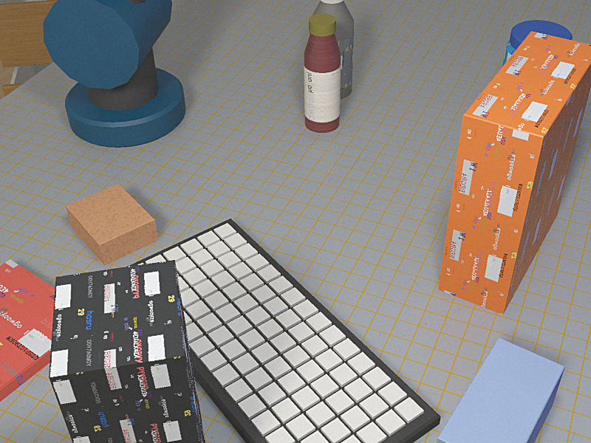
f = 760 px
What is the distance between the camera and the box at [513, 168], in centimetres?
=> ~58.7 centimetres.
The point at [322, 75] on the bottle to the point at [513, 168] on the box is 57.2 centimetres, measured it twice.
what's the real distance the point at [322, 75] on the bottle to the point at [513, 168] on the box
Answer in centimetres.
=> 57.2 centimetres.
